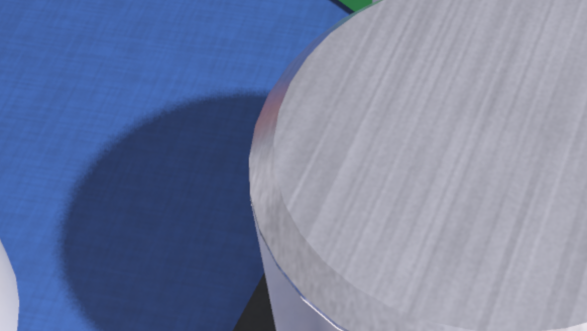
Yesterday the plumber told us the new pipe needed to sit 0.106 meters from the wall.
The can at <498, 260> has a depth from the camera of 0.166 meters.
